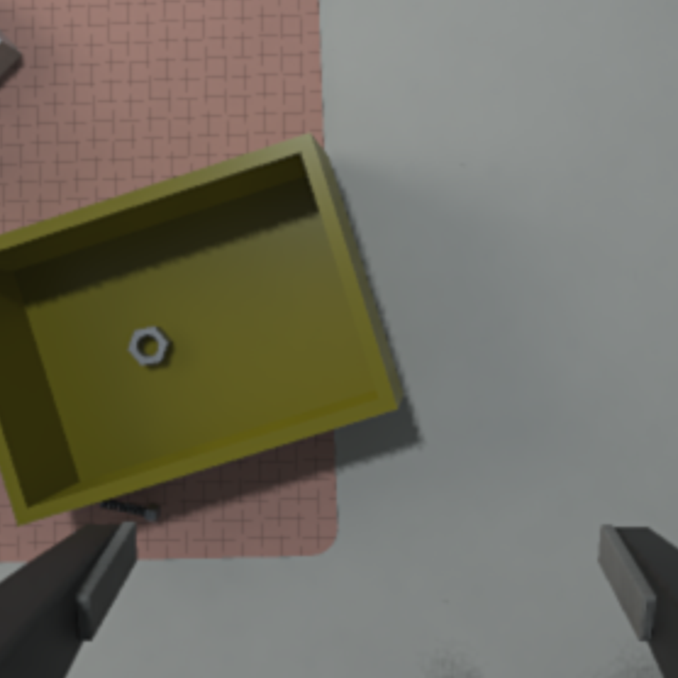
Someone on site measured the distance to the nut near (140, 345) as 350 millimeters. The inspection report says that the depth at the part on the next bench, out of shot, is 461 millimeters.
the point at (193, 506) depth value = 356 millimeters
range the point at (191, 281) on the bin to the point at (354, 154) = 89 millimeters
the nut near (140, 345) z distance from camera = 350 millimeters
